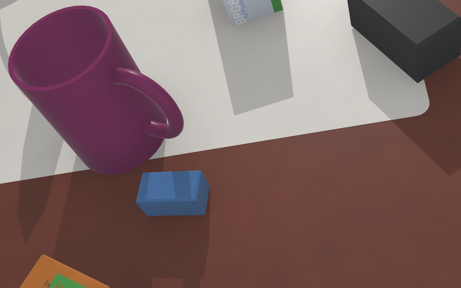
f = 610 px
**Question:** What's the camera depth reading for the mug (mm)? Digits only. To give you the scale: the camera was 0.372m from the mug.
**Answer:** 372

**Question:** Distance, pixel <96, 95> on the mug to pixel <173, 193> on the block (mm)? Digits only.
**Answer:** 77

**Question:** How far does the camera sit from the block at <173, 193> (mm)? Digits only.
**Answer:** 386

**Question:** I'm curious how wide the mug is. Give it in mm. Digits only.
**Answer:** 67

